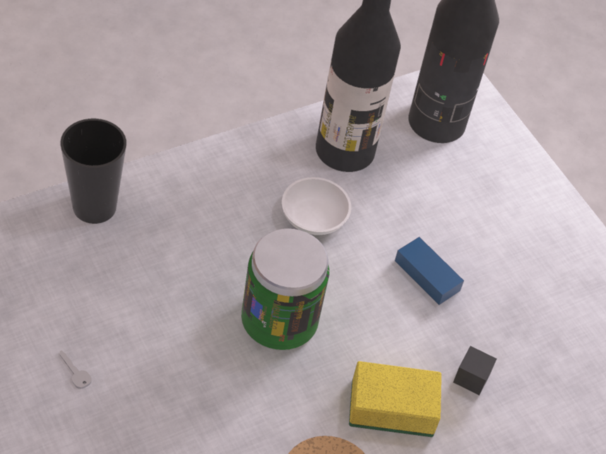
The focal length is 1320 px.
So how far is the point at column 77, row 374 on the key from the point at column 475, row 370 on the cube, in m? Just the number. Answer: 0.43
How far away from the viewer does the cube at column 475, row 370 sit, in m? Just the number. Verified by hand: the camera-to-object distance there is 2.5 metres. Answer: 2.5
